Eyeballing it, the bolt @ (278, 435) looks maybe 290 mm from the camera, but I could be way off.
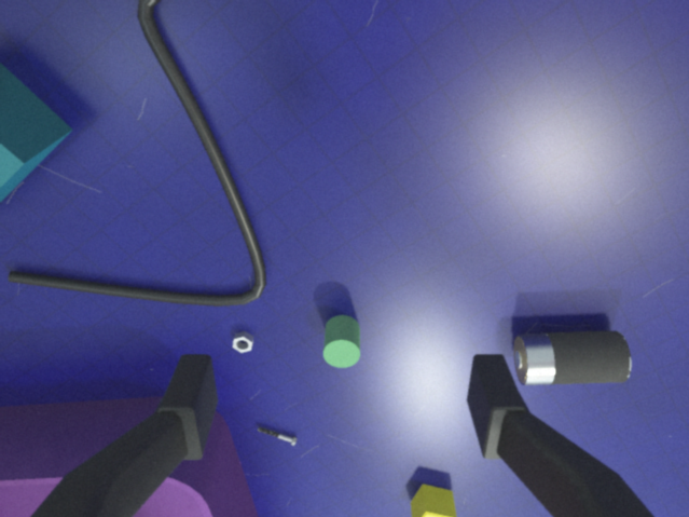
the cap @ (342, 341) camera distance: 257 mm.
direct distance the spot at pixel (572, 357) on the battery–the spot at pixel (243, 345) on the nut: 168 mm.
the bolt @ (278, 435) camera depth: 320 mm.
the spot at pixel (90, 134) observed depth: 224 mm.
